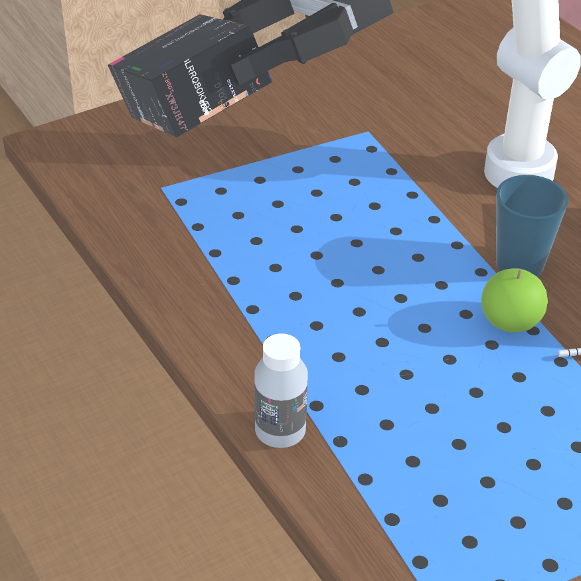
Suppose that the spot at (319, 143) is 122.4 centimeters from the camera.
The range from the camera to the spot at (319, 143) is 122.4 centimeters.
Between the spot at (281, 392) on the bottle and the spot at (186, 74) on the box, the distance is 23.5 centimeters.
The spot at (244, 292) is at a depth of 106.1 centimeters.
